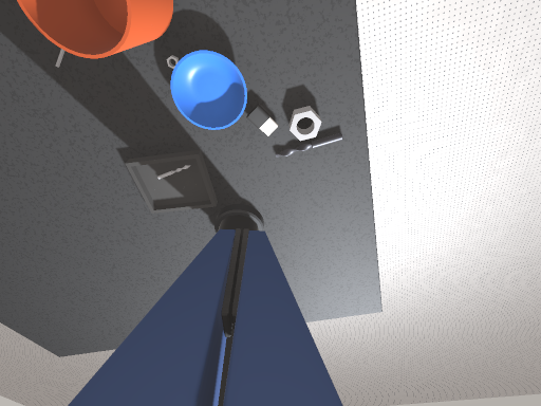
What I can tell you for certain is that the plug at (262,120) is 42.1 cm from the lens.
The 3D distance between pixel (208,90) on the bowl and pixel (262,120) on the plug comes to 9.2 cm.
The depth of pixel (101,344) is 91.7 cm.
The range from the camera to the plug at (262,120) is 42.1 cm.
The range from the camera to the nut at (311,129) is 43.2 cm.
